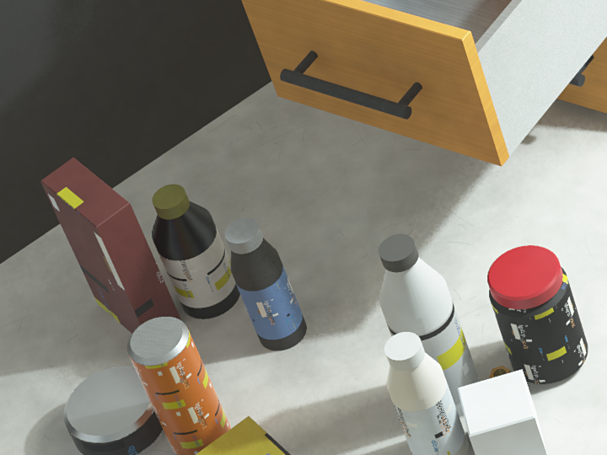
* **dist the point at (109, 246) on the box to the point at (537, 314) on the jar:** 0.38 m
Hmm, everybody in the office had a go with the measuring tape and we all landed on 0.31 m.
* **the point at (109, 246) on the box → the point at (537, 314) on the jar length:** 0.31 m
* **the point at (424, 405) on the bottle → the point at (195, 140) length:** 0.42 m
